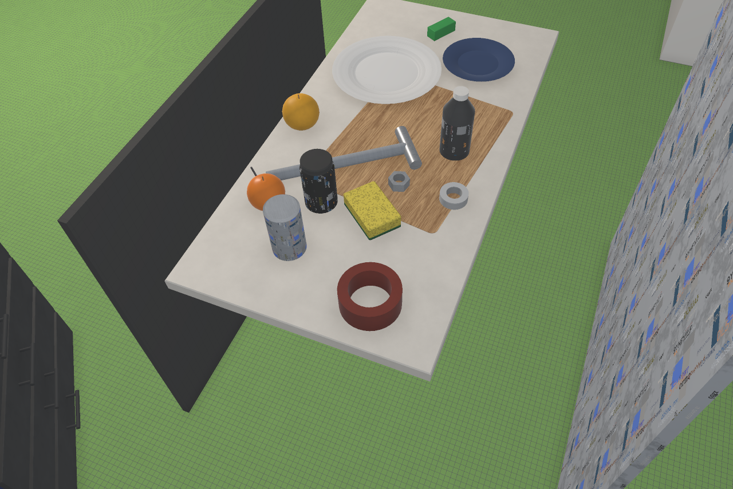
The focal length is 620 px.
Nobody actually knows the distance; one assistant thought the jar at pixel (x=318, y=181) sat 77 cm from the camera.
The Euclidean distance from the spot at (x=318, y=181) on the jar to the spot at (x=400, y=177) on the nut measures 20 cm.
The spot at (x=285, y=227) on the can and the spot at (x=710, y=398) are 69 cm apart.
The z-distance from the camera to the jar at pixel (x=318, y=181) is 117 cm.
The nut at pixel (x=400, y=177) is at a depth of 129 cm.
